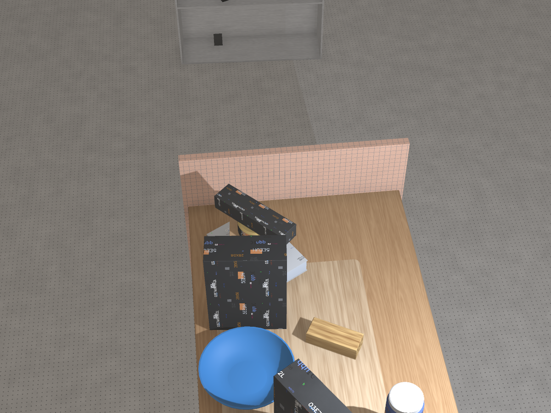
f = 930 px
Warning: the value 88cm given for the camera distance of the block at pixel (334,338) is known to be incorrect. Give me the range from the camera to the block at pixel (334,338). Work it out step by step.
Physical span ≈ 5.3 cm
Endpoints: (330, 350), (338, 325)
Apparent span = sqrt((338 - 330)^2 + (350 - 325)^2) = 26 px
Depth = focal length * physical span / apparent span = 930 * 5.3 / 26 = 189.6 cm
